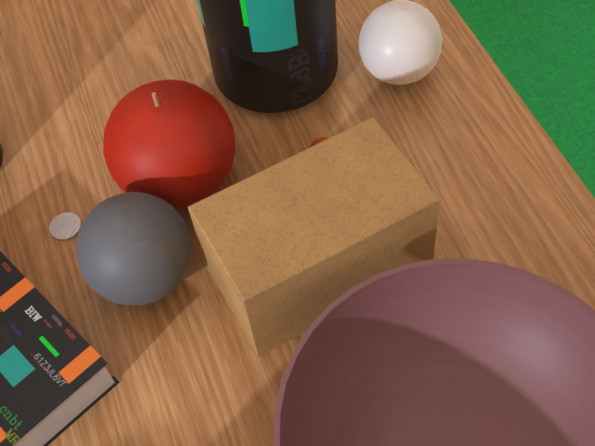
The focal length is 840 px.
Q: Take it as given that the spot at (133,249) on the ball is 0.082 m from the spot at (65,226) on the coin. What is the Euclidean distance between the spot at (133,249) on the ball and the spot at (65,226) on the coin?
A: 0.082 m
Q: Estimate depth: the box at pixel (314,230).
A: 0.357 m
